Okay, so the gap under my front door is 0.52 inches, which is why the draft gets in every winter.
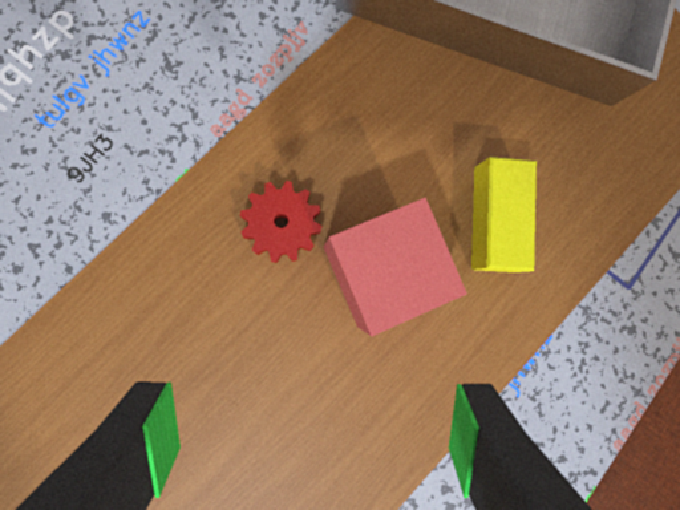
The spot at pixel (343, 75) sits 11 inches from the camera.
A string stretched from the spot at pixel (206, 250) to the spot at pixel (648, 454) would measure 45 inches.
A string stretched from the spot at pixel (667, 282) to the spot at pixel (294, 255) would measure 9 inches.
